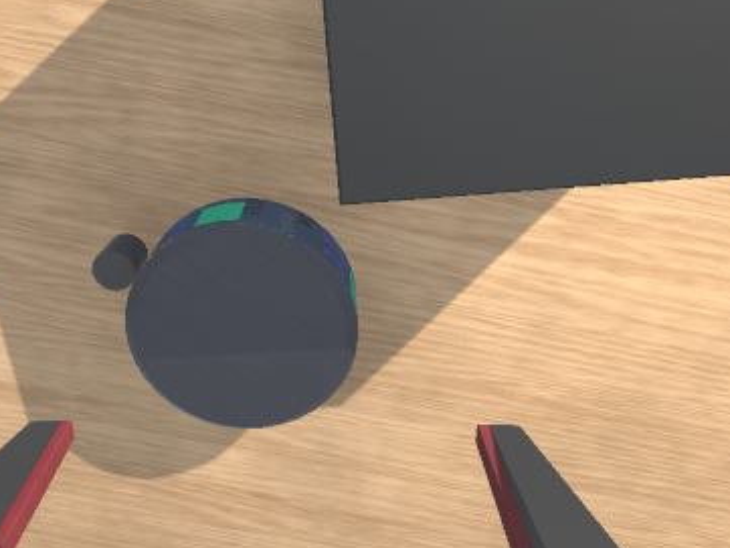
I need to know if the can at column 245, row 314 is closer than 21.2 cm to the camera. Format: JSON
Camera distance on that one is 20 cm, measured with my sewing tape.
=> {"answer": true}
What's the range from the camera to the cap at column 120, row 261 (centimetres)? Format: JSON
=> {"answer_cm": 20.7}
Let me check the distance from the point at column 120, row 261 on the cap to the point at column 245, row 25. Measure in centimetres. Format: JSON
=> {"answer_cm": 8.9}
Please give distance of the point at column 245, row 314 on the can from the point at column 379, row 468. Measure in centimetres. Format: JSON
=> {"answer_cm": 10.5}
